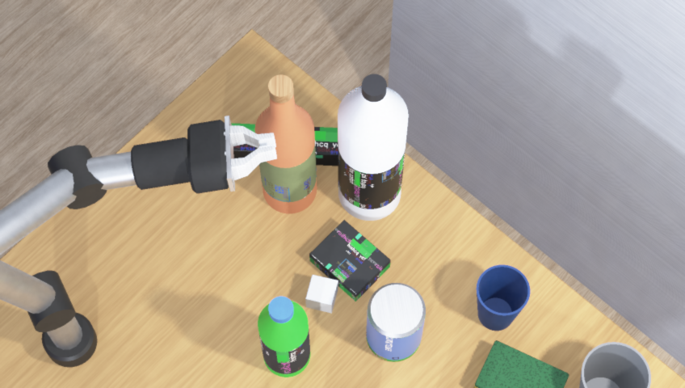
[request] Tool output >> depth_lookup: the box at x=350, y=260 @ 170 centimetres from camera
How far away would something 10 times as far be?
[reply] 1700 centimetres
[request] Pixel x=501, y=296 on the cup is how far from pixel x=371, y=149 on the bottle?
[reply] 28 centimetres
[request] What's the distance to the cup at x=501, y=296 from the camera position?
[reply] 170 centimetres
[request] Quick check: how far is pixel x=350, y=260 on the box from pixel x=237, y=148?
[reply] 21 centimetres
